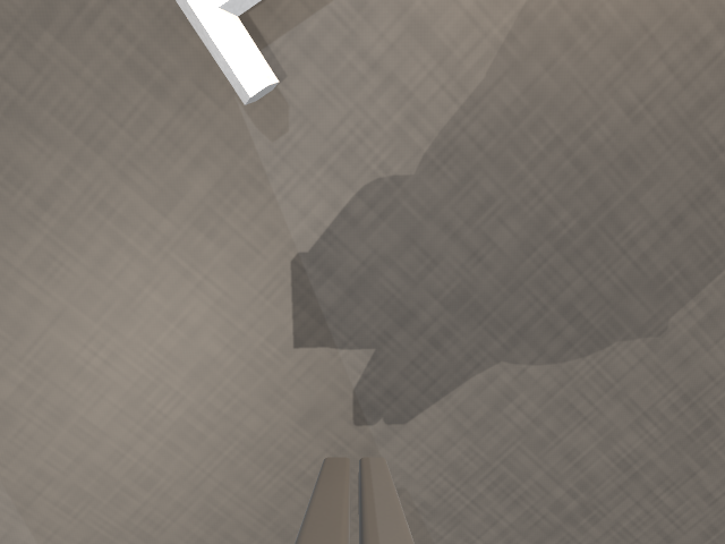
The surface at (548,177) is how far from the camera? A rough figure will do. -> 4 inches
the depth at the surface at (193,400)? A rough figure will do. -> 5 inches
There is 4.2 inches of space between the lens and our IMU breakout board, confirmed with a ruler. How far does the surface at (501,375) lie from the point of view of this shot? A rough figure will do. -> 5 inches
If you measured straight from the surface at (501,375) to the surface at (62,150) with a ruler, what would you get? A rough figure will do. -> 4 inches
